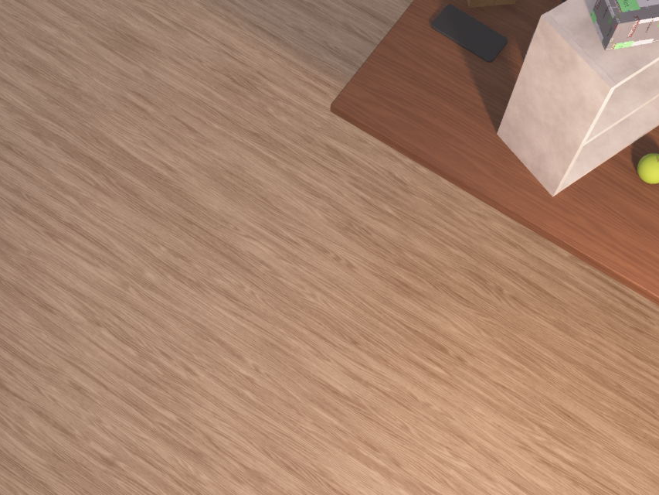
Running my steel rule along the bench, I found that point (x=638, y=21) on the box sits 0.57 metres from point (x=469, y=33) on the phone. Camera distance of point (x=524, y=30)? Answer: 2.08 metres
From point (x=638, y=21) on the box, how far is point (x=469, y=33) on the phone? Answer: 0.57 metres
